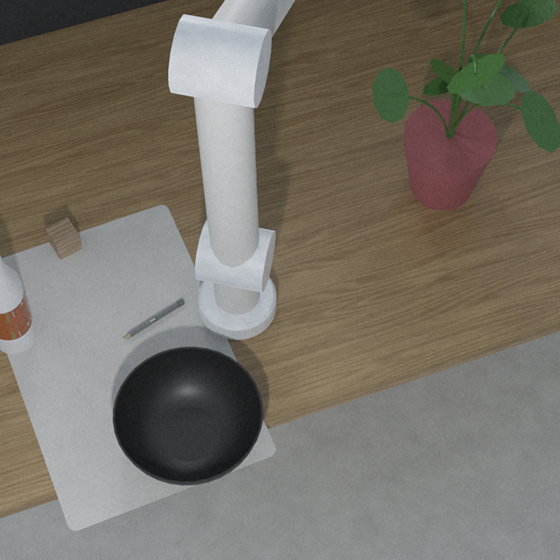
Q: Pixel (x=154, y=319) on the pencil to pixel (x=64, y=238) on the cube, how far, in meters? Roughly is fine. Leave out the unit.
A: 0.2
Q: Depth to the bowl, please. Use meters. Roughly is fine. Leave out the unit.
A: 1.8
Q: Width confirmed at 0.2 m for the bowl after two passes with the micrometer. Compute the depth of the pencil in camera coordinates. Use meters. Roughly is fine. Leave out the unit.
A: 1.9
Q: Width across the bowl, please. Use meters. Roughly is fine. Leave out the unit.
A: 0.2
